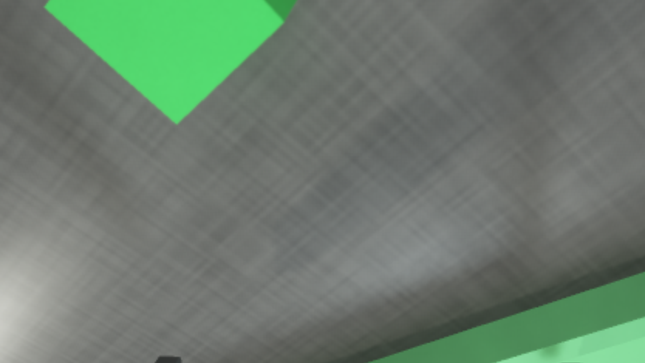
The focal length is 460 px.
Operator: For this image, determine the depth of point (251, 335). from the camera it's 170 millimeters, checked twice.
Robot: According to the information above, 170 millimeters.
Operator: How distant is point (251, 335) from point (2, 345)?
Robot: Straight line: 95 millimeters.
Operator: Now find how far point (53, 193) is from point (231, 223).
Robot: 54 millimeters
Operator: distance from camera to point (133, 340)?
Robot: The depth is 174 millimeters.
